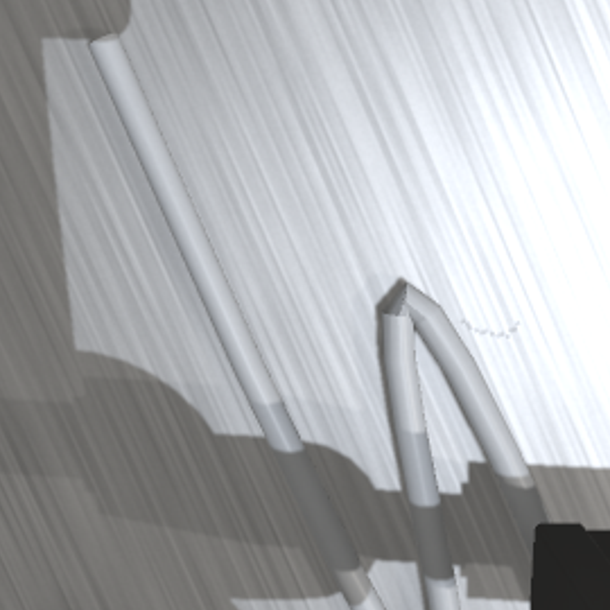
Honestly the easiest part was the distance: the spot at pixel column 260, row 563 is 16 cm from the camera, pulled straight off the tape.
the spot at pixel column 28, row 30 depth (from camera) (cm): 14.7
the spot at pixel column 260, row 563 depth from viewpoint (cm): 16
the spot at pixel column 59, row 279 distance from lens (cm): 15.4
